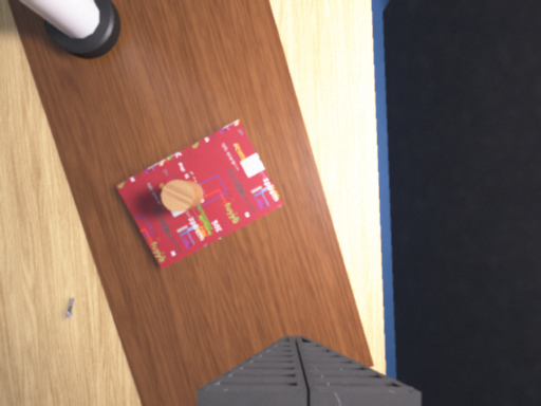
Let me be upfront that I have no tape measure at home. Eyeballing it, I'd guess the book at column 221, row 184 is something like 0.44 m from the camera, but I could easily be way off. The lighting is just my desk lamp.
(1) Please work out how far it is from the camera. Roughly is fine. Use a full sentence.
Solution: In camera coordinates, the book at column 221, row 184 has a depth of 0.38 m.
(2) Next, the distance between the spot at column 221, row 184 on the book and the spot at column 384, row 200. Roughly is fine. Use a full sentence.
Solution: The Euclidean distance from the spot at column 221, row 184 on the book to the spot at column 384, row 200 measures 0.78 m.
